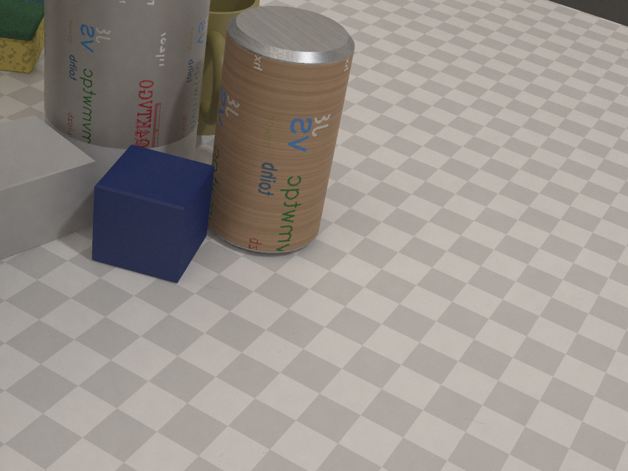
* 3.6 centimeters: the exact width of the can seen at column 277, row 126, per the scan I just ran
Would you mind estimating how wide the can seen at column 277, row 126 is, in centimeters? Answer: 3.6
